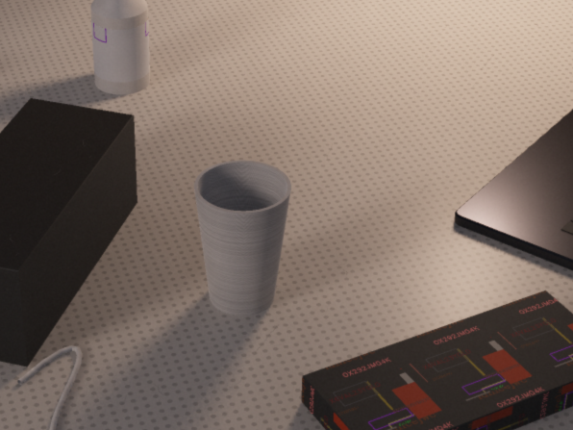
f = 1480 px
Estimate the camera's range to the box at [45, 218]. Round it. The box at [45, 218] sits about 48 inches away.
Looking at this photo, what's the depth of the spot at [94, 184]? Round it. I'd say 50 inches.
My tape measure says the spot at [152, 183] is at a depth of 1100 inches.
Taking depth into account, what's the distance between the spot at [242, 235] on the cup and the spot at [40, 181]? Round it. Close to 7 inches.
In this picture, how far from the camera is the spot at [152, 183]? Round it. 1100 inches can't be right. It looks like about 57 inches.
